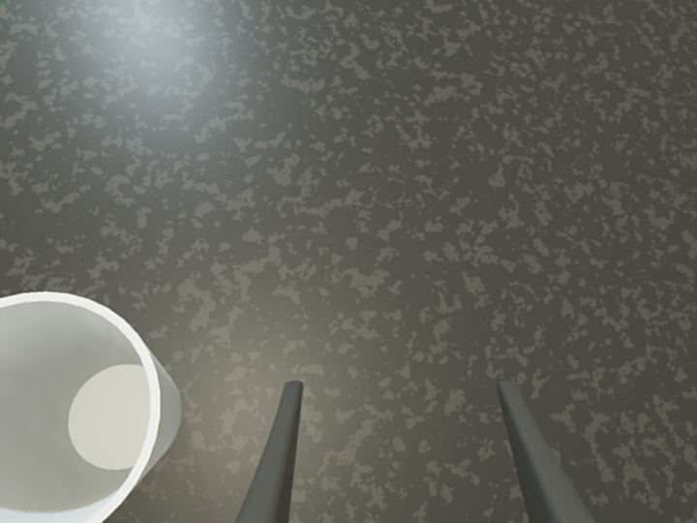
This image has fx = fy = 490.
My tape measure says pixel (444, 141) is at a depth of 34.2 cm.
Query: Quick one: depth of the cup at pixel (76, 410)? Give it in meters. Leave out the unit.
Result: 0.26
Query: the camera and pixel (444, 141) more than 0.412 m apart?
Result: nope
